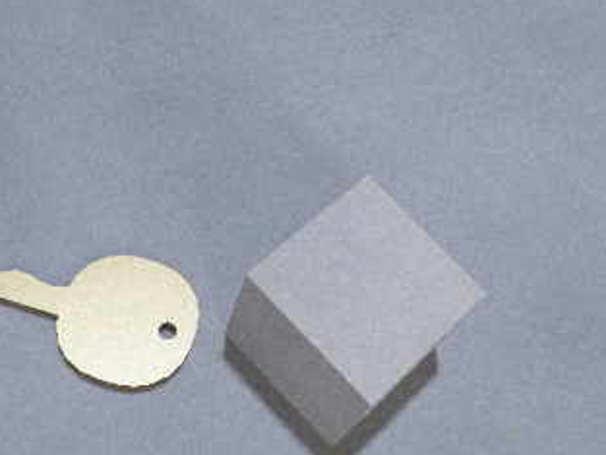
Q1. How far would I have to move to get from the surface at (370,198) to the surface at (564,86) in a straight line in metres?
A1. 0.091 m

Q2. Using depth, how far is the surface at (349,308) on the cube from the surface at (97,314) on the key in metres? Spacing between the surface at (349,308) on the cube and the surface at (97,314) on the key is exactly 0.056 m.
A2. 0.056 m

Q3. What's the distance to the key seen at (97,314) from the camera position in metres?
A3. 0.214 m

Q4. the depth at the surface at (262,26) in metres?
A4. 0.257 m

